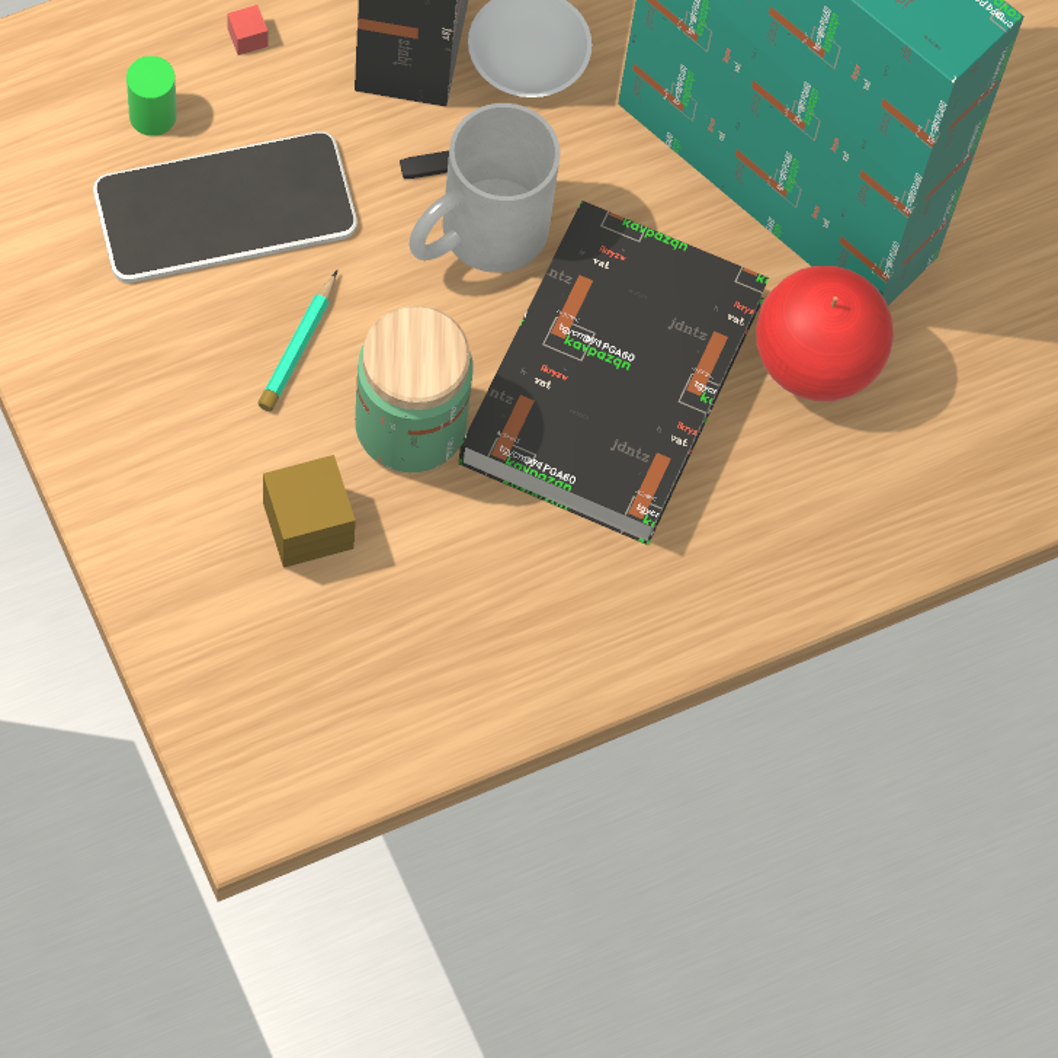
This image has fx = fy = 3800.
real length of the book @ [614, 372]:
0.19 m
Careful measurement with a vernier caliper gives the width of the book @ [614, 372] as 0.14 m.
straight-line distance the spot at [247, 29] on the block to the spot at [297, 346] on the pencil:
0.24 m
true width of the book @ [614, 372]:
0.14 m
